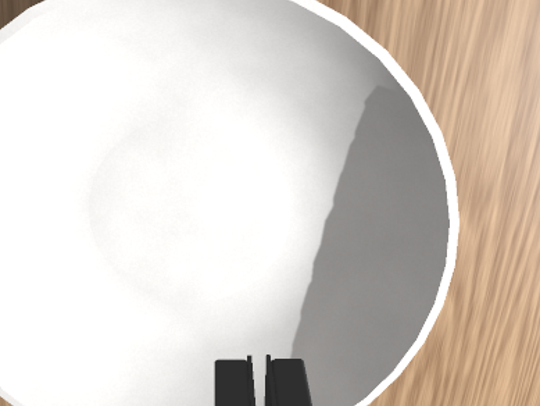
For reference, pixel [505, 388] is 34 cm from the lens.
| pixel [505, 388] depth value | 34 cm |
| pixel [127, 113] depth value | 27.2 cm |
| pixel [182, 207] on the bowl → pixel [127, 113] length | 4.5 cm |
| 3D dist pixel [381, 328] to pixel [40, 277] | 14.2 cm |
